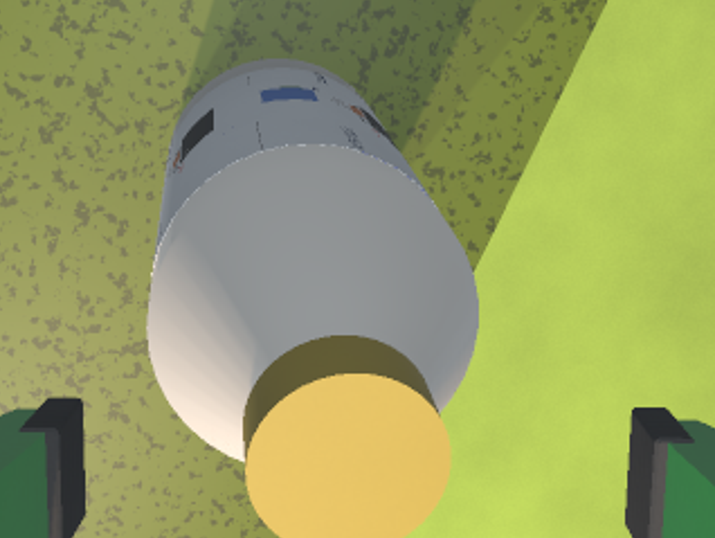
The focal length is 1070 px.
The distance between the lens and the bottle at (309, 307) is 17 centimetres.
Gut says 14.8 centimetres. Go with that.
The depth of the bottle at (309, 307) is 17 centimetres.
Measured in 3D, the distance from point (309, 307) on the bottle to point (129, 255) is 15.2 centimetres.
